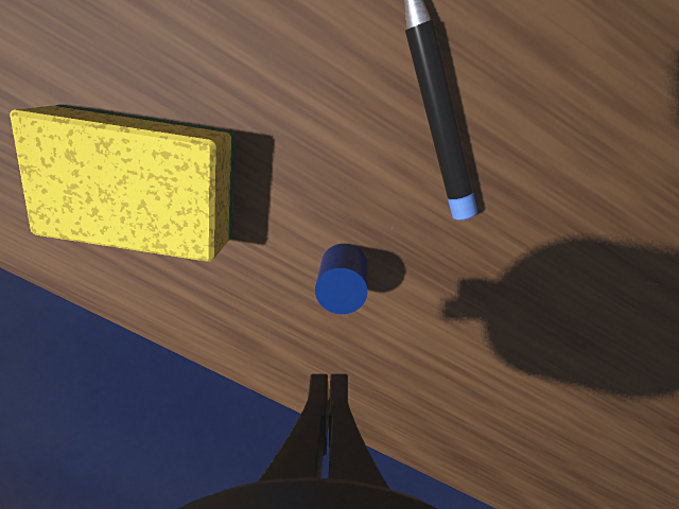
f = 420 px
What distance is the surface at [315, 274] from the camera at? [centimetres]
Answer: 23.5 cm
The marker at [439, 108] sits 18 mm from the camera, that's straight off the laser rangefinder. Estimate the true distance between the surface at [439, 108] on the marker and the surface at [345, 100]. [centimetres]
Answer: 4.4 cm
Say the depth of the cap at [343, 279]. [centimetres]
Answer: 20 cm
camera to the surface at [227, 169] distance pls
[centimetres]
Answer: 20 cm
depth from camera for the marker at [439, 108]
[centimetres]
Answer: Roughly 18.4 cm. The 18 mm figure must have the wrong number or unit.
